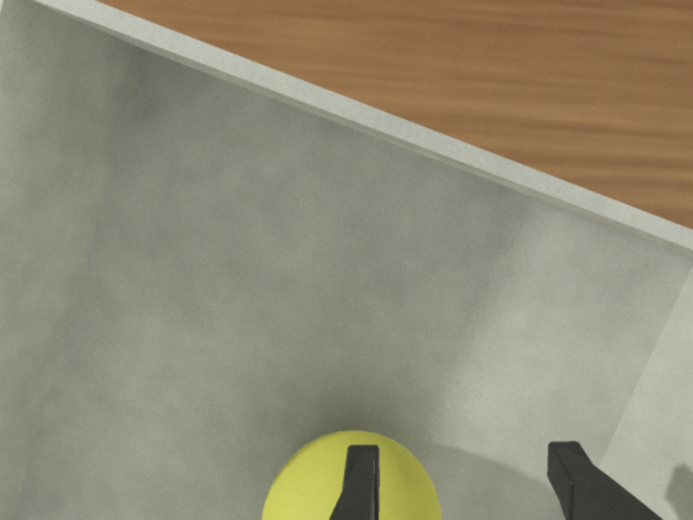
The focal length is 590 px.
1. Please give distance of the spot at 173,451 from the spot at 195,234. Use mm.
Approximately 79 mm.
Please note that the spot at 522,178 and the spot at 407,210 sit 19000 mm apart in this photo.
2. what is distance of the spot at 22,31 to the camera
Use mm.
It's roughly 127 mm from the lens.
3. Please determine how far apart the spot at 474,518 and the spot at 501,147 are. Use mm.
136 mm
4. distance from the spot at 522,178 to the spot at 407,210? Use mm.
About 79 mm, going by the photo. Is 19000 mm a typo?
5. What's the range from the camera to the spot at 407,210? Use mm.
It's roughly 198 mm from the lens.
